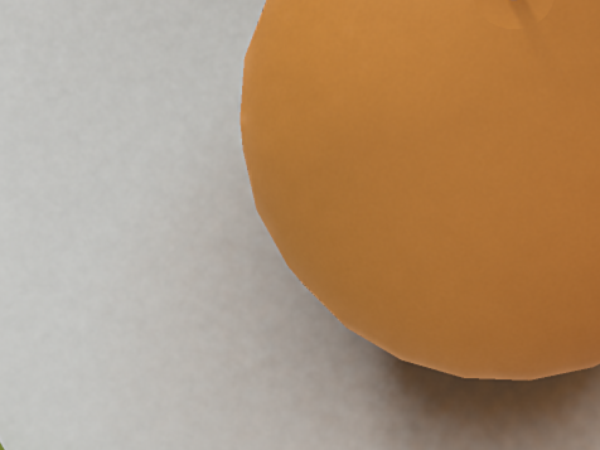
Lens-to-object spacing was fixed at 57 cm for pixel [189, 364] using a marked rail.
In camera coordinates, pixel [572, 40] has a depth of 50.7 cm.
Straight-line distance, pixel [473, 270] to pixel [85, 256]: 9.2 cm.
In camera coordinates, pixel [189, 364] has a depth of 57 cm.
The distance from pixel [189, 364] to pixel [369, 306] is 5.5 cm.
